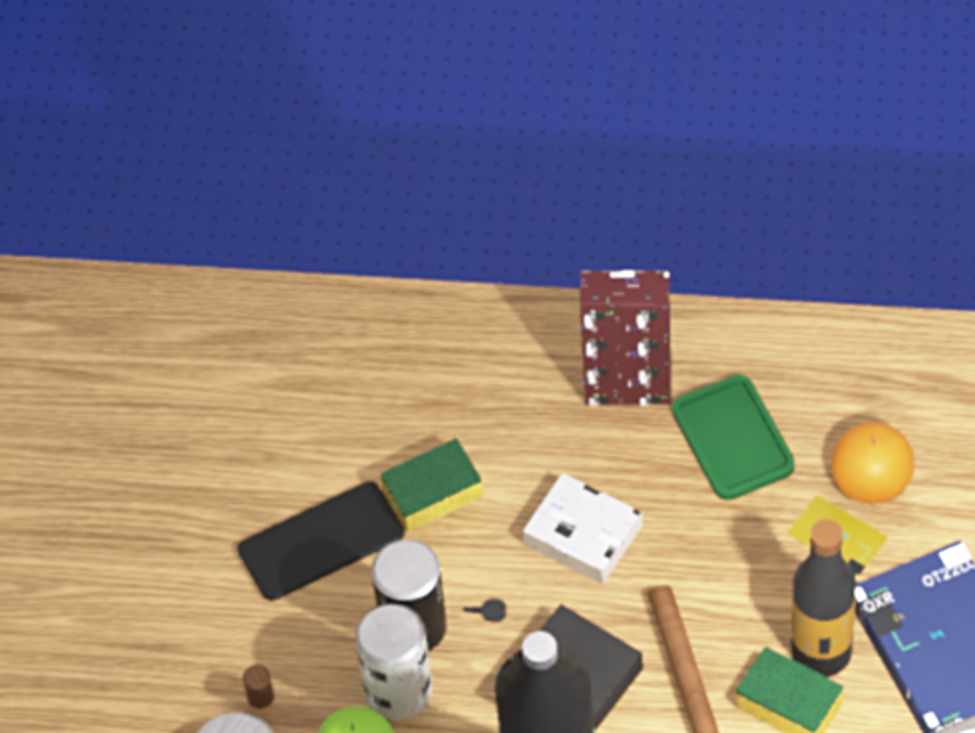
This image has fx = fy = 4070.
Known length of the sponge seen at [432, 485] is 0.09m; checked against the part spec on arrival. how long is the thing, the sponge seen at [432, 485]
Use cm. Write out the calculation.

Actual span = 9.0 cm (from the question)
There's nothing to calculate: the length is 9.0 cm.
